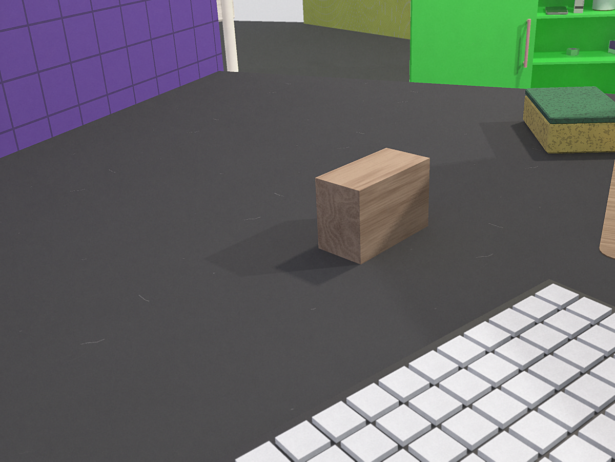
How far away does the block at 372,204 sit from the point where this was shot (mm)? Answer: 437mm
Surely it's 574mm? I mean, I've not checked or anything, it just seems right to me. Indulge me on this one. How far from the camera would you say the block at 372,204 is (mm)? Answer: 437mm
